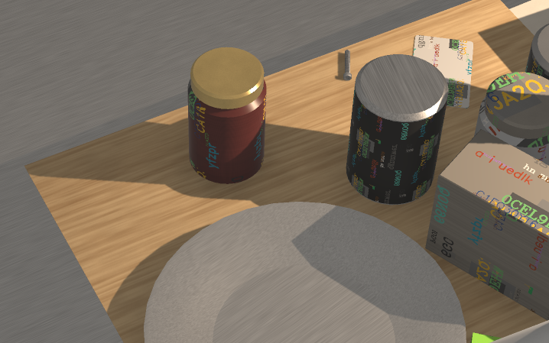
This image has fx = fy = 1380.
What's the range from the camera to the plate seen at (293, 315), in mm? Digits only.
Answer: 1071
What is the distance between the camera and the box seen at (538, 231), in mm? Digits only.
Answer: 1021
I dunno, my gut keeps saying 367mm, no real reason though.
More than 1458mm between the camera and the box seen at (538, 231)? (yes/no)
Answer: No.
